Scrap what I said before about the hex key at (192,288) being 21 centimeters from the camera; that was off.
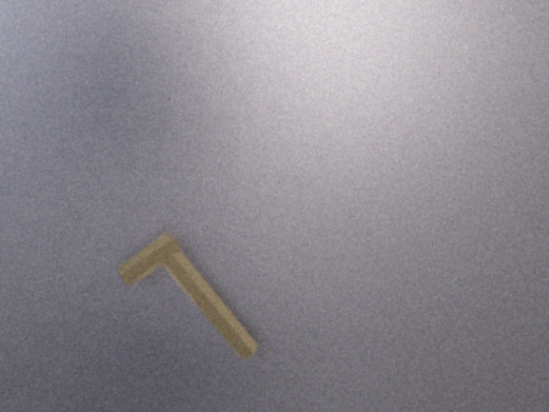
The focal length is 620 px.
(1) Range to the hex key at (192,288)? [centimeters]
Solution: 18.5
